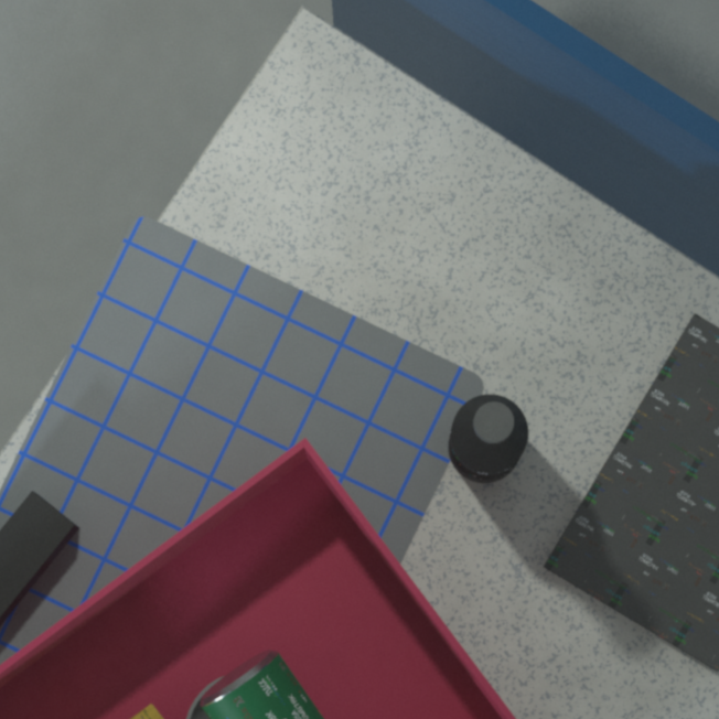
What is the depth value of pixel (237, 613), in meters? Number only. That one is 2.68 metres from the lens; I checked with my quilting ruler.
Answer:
2.68
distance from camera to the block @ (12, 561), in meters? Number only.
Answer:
2.64
